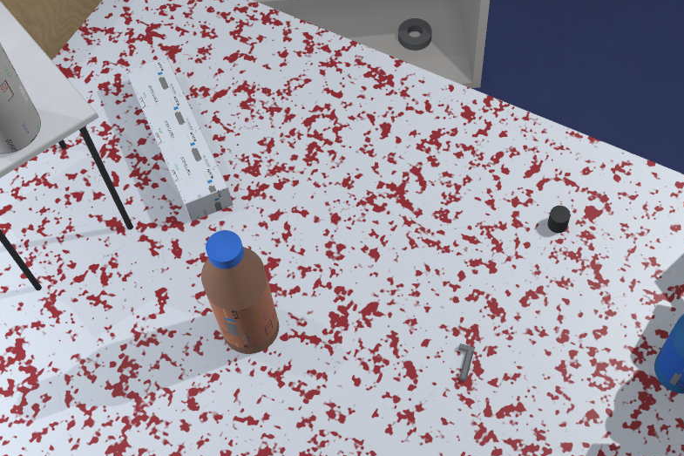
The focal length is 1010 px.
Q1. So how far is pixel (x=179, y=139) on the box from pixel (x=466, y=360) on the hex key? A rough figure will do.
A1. 38 cm.

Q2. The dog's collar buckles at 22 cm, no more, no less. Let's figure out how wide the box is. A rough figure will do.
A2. 5 cm.

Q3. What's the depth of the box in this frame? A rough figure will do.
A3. 105 cm.

